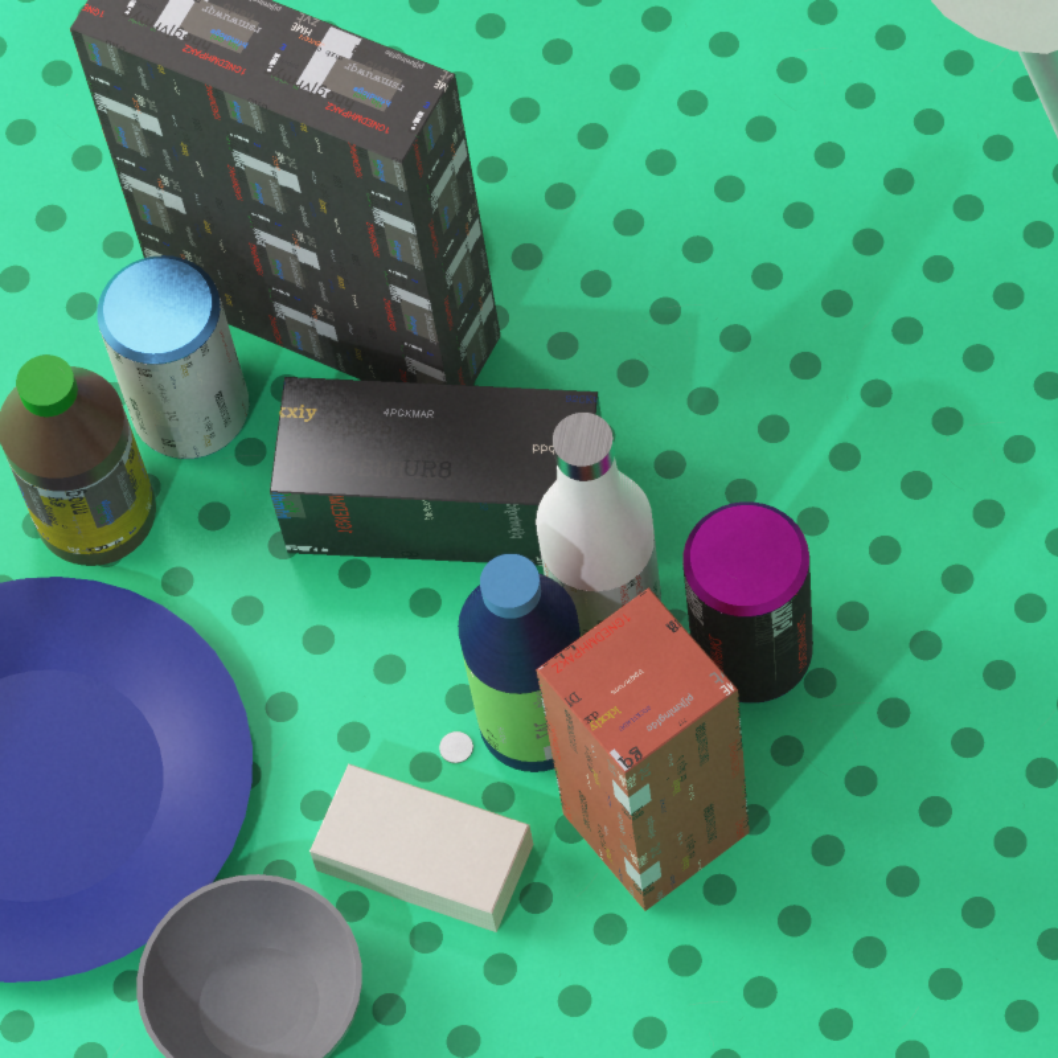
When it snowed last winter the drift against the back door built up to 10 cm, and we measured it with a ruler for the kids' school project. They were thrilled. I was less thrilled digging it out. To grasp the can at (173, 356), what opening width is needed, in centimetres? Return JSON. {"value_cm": 7}
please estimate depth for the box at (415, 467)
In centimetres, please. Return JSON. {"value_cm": 226}
